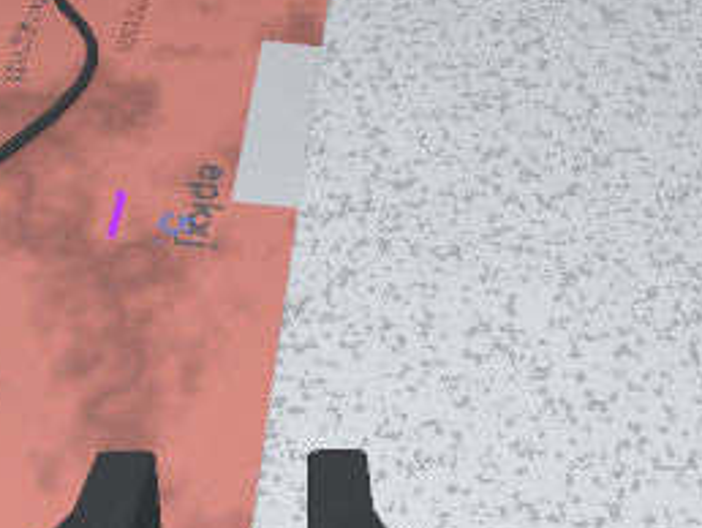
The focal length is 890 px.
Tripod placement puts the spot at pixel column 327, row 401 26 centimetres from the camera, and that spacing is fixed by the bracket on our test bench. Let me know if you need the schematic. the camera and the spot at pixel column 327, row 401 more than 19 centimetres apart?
yes
